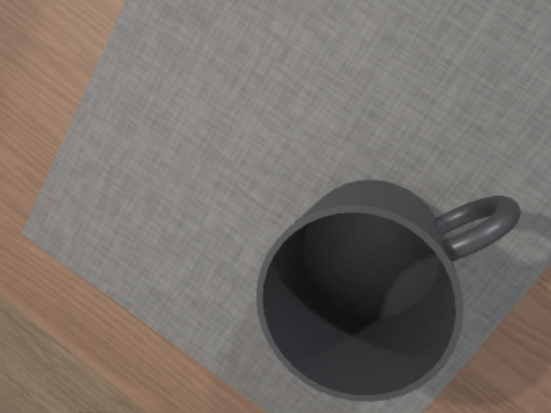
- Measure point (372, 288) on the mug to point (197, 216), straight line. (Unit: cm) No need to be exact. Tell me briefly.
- That's roughly 12cm.
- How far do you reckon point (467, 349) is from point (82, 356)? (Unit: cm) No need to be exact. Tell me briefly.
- ~27cm
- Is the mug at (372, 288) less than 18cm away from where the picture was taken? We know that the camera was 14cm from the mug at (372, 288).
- yes
